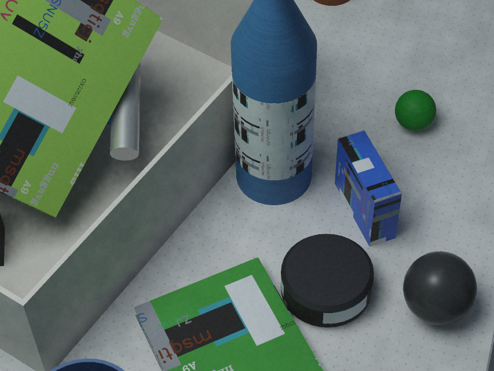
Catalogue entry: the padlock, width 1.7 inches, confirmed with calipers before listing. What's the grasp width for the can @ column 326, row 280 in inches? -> Around 3.3 inches
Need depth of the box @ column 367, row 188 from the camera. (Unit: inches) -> Around 40.8 inches
